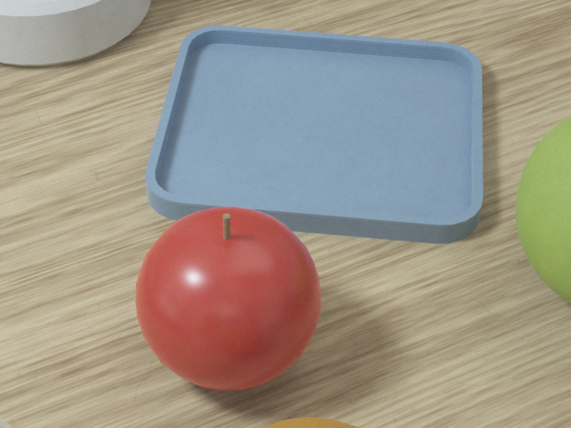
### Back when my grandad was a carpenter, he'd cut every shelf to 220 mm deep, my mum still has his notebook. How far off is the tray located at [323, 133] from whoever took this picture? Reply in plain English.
The camera is separated from the tray located at [323, 133] by 551 mm.

